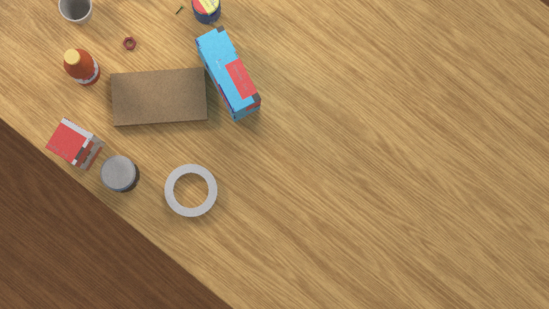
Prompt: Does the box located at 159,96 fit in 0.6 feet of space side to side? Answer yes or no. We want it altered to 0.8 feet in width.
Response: yes

